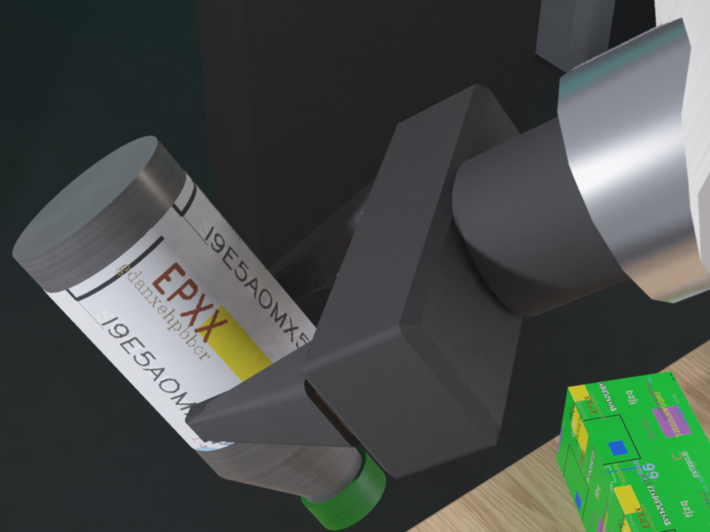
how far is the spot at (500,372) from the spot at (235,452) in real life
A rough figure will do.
4 inches
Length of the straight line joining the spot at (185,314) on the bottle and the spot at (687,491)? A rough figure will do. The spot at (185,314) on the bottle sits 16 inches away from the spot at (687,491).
16 inches
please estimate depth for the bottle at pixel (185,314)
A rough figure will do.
16 inches
